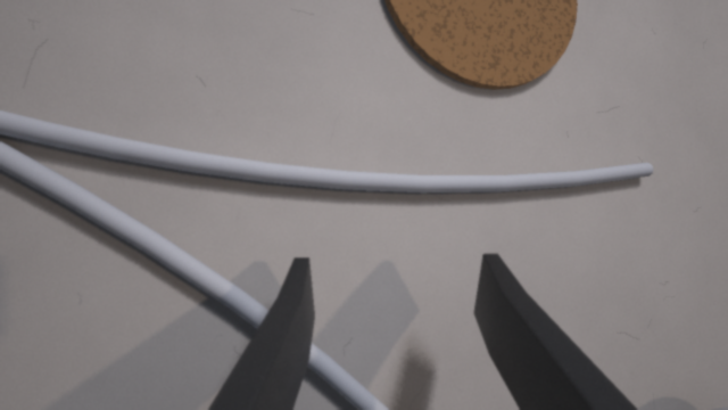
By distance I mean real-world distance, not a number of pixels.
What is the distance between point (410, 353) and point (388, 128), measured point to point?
around 84mm
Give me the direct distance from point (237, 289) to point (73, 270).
around 47mm
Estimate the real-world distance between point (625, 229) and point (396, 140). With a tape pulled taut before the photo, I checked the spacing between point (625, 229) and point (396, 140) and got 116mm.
116mm
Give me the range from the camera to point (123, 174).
around 121mm
